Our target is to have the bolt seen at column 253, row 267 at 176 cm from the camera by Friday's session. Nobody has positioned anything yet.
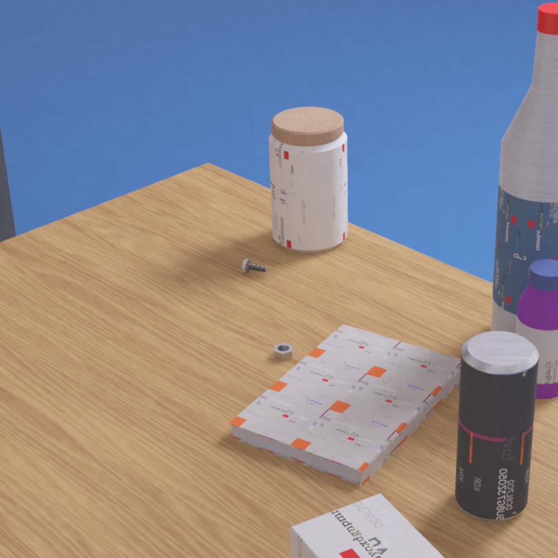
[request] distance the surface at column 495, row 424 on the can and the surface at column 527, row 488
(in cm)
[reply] 7.4 cm
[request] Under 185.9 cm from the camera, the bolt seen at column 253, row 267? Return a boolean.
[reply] True
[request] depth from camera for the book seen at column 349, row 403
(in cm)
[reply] 104.3 cm
